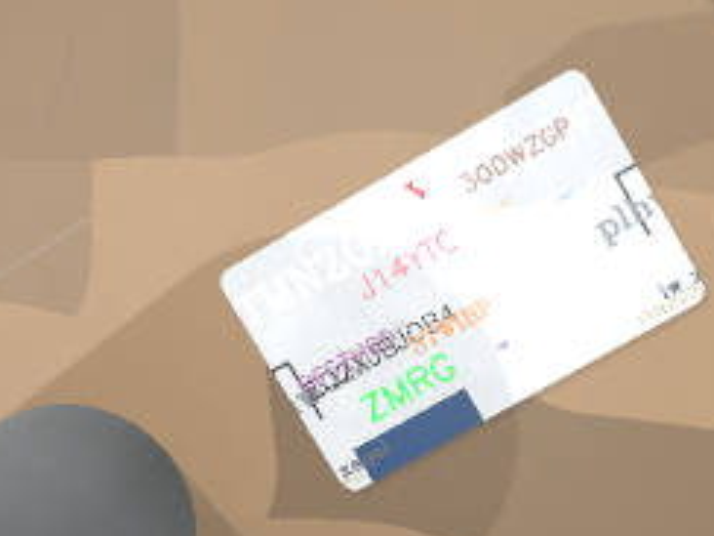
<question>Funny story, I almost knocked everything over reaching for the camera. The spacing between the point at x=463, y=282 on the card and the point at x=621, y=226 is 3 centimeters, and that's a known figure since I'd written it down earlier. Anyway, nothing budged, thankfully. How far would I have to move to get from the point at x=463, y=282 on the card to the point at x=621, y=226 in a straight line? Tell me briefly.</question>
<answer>From the point at x=463, y=282 on the card to the point at x=621, y=226 it is 3 centimeters.</answer>
